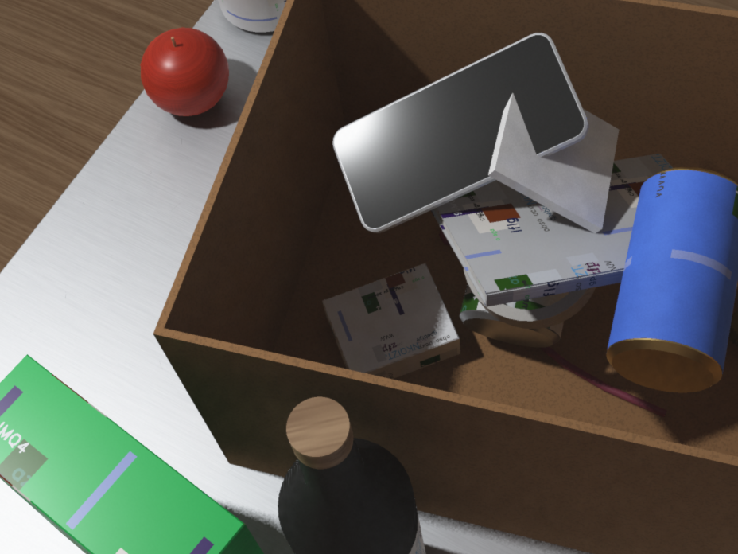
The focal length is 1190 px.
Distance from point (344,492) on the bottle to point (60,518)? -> about 16.4 cm
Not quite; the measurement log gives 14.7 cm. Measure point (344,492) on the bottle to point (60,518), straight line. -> 14.7 cm
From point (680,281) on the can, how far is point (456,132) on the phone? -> about 16.1 cm
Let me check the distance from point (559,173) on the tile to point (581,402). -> about 17.7 cm
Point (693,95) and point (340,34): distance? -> about 23 cm
